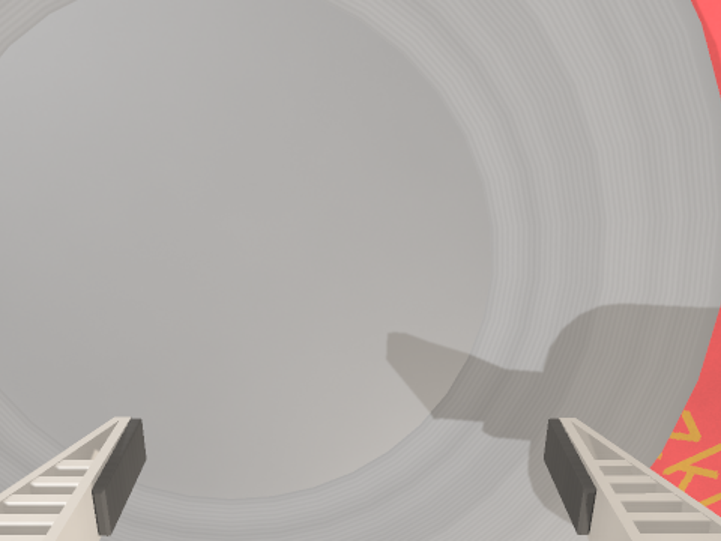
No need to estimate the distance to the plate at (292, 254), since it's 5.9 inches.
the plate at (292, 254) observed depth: 5.9 inches
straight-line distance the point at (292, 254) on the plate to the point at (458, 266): 1.5 inches
